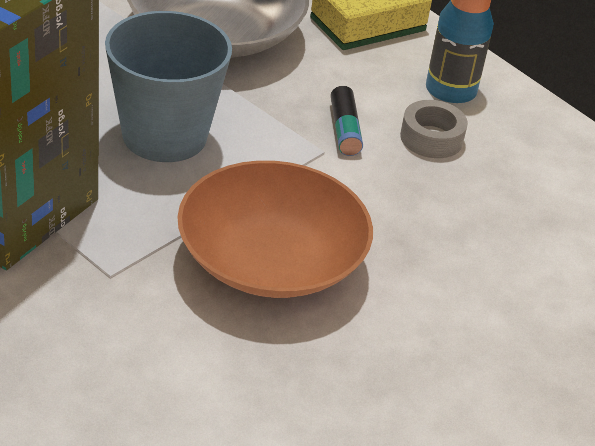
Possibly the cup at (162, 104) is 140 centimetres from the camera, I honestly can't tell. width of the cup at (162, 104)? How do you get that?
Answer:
Depth ≈ 90.7 cm
Edge pixels: (114, 95), (225, 74)
Span in pixels = sqrt((225 - 114)^2 + (95 - 74)^2) = 113 px
Focal length ≈ 1300 px
True span = depth * span in pixels / focal length = 90.7 * 113 / 1300 = 7.9 cm
